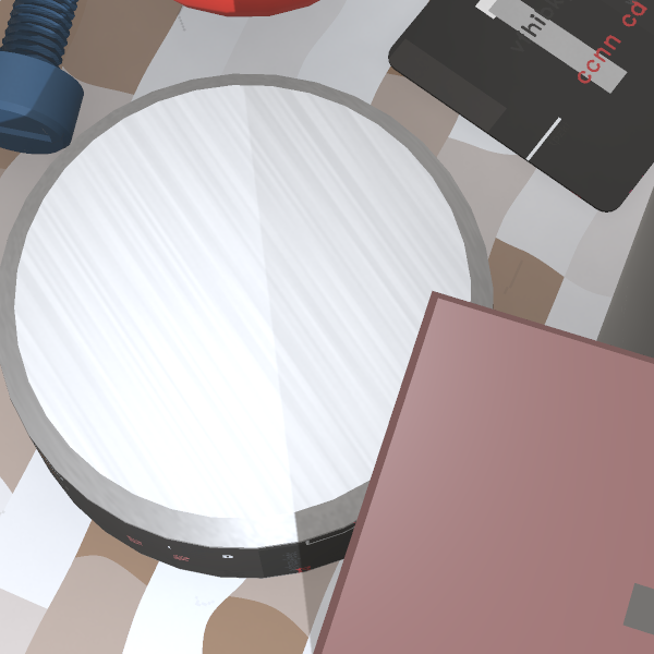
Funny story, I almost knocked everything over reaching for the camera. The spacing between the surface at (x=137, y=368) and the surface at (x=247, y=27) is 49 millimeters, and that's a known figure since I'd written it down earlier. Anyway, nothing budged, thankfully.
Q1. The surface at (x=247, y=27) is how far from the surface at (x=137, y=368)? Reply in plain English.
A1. I get 49 millimeters.

